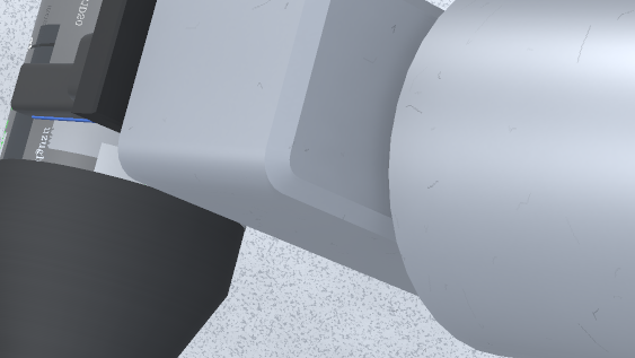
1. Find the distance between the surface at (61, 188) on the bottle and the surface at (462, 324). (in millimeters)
94
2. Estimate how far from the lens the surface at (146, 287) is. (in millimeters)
474
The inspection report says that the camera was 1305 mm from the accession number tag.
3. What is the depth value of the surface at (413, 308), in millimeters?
1075
